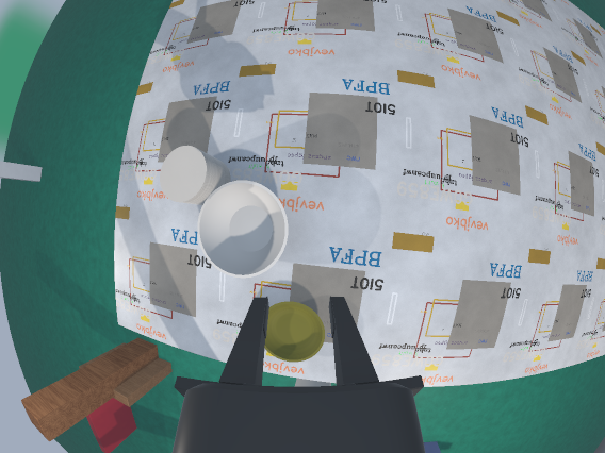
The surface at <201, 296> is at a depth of 302 mm.
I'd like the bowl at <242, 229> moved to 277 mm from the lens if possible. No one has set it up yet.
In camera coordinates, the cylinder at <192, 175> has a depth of 236 mm.
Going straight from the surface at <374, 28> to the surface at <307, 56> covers 109 mm.
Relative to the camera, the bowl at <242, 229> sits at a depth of 289 mm.
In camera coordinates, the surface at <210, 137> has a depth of 299 mm.
